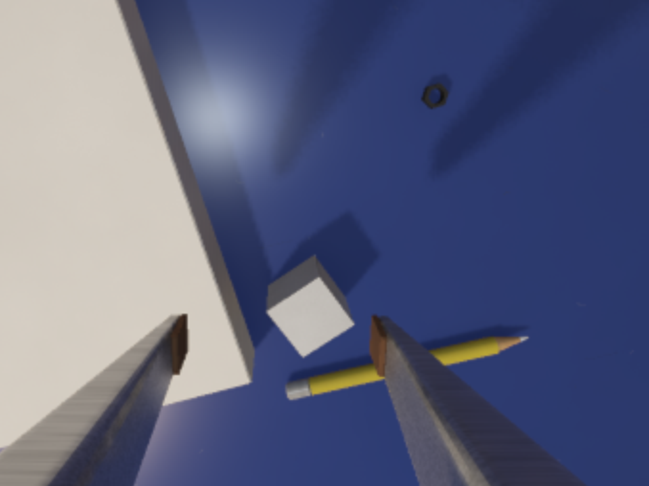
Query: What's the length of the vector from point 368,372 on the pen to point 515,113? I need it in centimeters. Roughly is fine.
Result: 14 centimetres.
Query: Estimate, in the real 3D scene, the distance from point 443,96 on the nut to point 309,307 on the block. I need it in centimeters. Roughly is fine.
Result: 11 centimetres.
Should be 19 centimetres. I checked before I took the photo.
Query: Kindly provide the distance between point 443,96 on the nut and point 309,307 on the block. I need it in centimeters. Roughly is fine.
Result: 19 centimetres.
